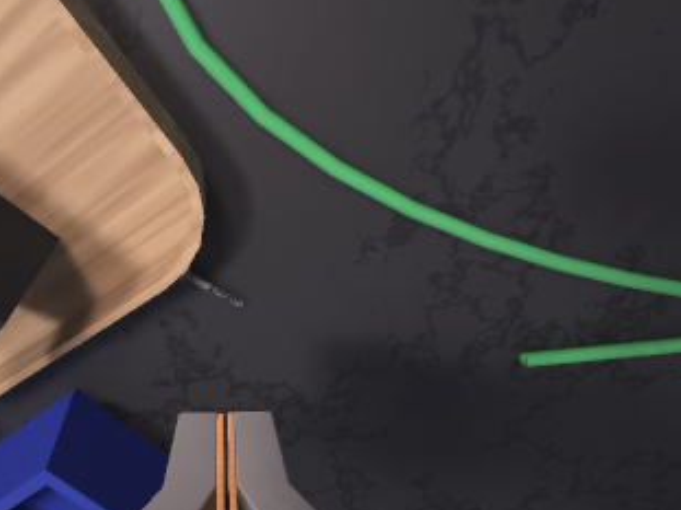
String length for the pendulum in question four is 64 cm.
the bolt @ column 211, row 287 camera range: 17.6 cm.
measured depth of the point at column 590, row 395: 24.5 cm.
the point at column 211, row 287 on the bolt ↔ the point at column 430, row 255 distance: 8.1 cm.
